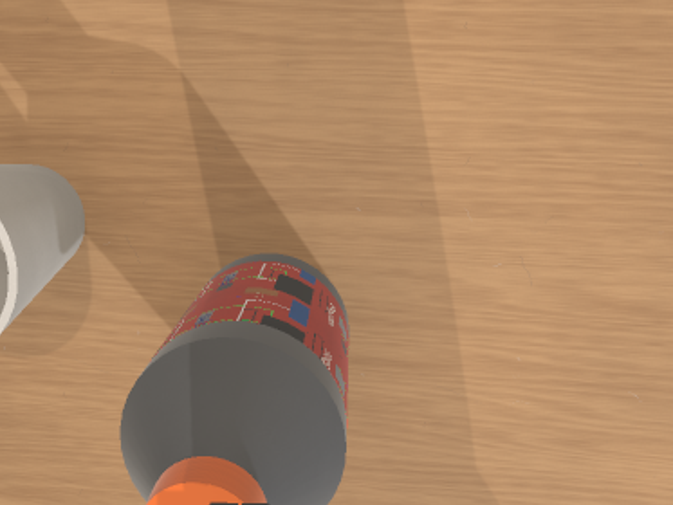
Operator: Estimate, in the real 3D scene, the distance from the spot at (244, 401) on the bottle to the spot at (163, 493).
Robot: It comes to 3.7 centimeters.
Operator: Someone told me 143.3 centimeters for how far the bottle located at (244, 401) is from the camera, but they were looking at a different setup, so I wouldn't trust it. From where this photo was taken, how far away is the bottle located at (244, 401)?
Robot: 20 centimeters.
